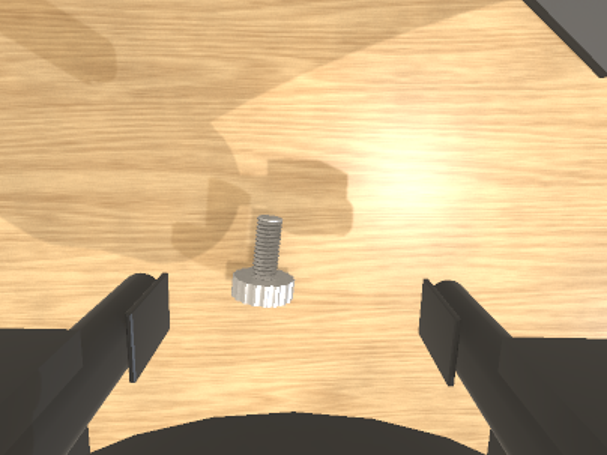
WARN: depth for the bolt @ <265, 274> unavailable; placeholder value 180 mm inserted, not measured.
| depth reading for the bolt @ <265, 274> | 224 mm. |
